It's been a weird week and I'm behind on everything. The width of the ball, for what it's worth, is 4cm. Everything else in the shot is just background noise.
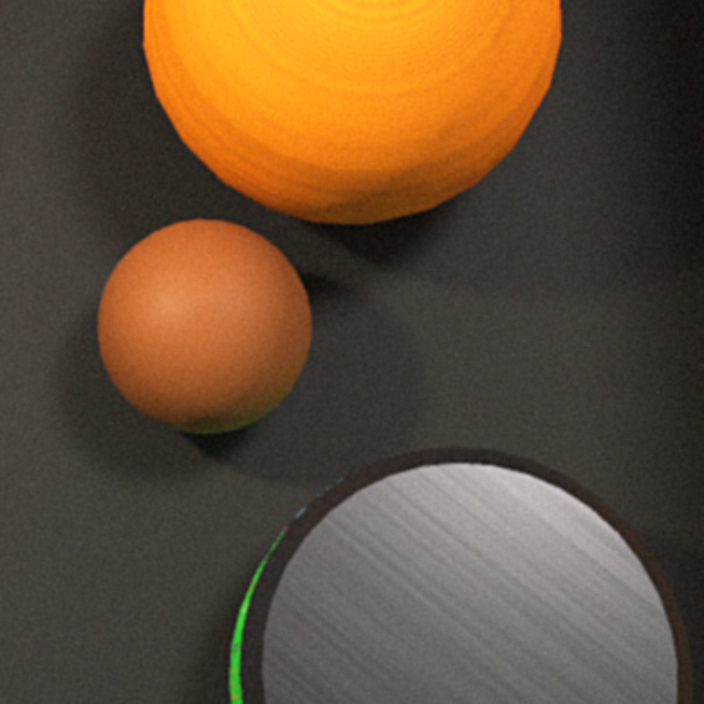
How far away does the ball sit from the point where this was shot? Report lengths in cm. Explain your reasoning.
True span ≈ 4.0 cm (from the question)
Endpoints: (98, 326), (309, 326)
Span in pixels = 309 − 98 = 211 px
Focal length ≈ 1980 px
Distance = focal length × true span / span in pixels = 1980 × 4.0 / 211 = 37.5 cm
